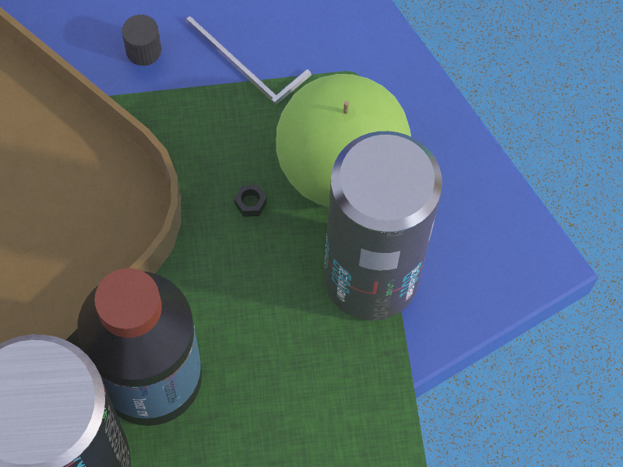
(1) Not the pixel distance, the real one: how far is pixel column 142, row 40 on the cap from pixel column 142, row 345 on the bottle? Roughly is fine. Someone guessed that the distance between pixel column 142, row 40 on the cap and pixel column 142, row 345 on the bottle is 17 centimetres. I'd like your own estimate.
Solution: 23 centimetres.
